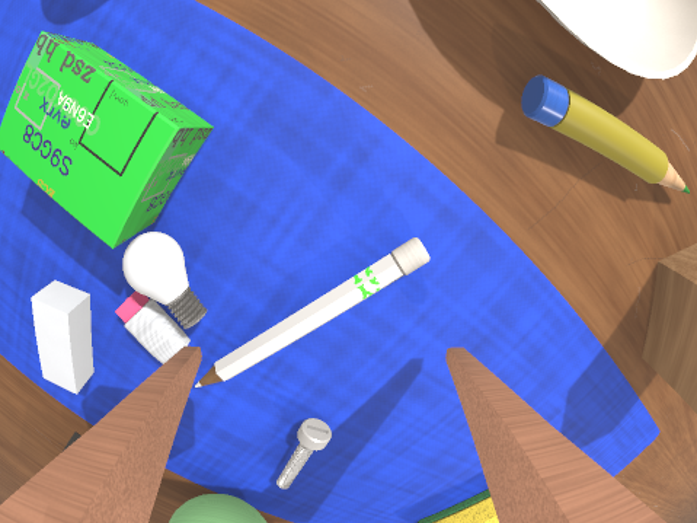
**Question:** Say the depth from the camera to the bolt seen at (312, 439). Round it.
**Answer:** ~15 cm

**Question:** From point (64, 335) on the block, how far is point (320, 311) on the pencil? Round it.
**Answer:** ~11 cm

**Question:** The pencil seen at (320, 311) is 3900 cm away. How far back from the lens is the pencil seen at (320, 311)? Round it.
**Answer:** Roughly 13 cm. The 3900 cm figure must have the wrong number or unit.

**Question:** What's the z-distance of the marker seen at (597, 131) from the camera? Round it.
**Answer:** ~10 cm

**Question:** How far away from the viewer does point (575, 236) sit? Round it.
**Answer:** ~13 cm

